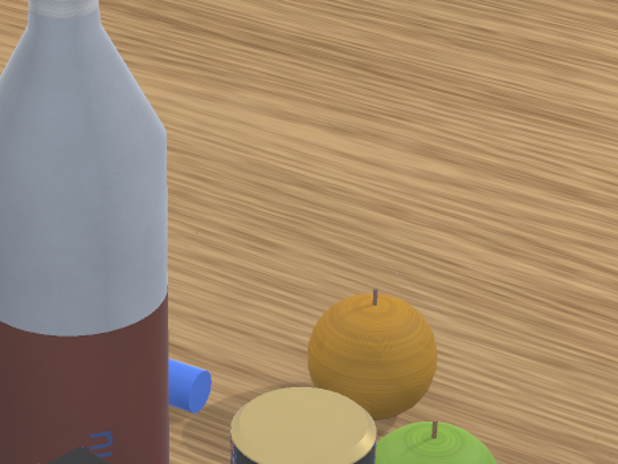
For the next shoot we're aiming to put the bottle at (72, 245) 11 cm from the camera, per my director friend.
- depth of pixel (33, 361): 93 cm.
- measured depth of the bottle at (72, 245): 90 cm.
